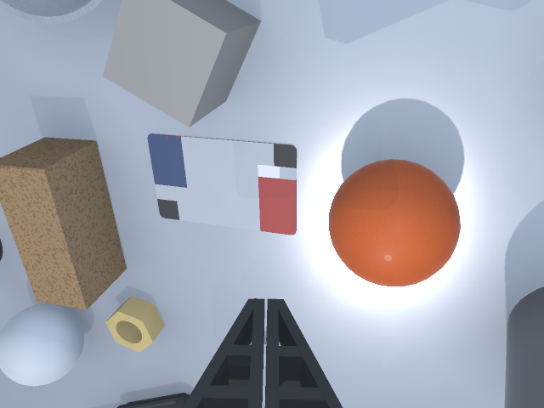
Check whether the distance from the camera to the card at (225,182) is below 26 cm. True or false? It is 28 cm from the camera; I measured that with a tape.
False
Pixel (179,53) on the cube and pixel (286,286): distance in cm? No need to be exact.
17
